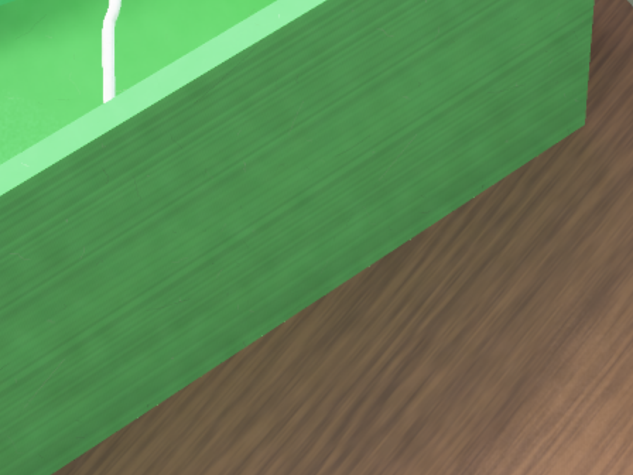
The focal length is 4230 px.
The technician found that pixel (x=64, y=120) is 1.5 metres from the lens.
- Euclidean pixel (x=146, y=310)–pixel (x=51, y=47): 0.2 metres.
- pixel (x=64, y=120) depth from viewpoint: 1.5 metres.
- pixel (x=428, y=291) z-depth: 1.4 metres.
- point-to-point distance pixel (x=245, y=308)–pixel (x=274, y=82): 0.1 metres.
